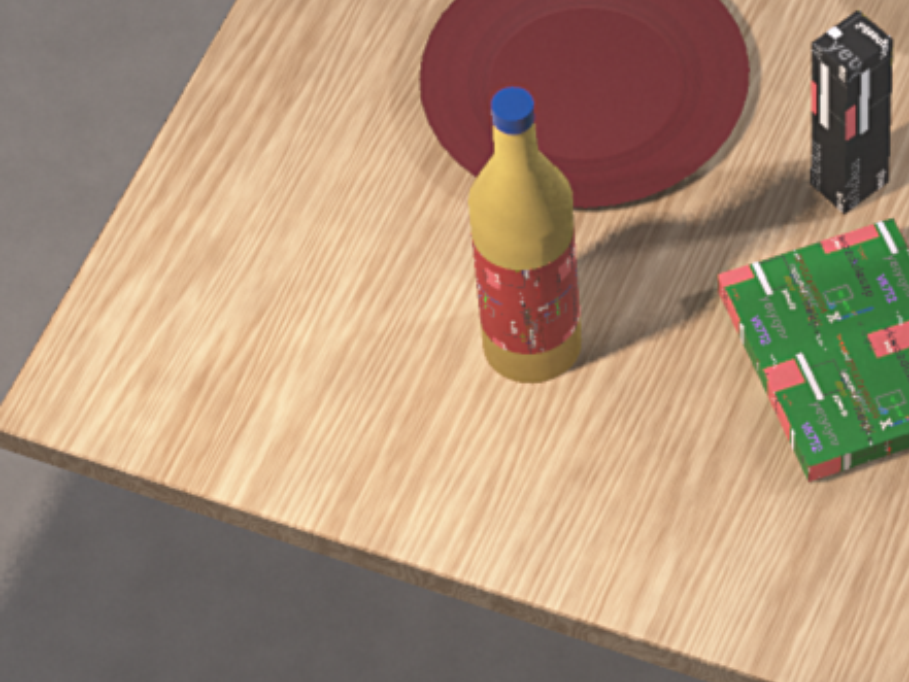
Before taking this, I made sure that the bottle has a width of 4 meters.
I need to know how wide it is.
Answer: 4 meters can't be right. It looks like about 0.07 meters.
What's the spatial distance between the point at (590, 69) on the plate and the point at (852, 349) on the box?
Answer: 0.35 meters
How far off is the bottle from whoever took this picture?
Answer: 3.15 meters
